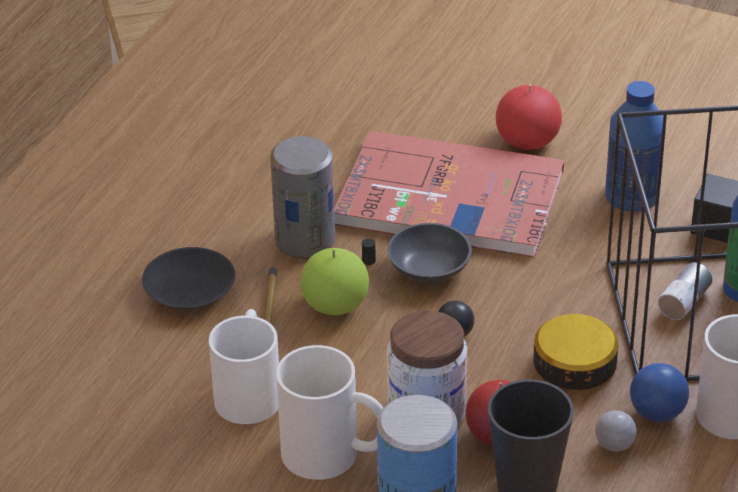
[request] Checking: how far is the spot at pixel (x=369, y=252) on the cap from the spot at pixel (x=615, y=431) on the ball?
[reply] 0.38 m
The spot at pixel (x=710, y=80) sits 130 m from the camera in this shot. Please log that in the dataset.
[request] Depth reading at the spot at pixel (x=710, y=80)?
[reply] About 2.55 m, going by the photo. Is 130 m a typo?
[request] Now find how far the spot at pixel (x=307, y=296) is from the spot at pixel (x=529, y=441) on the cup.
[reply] 0.37 m
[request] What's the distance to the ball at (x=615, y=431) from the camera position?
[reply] 2.05 m
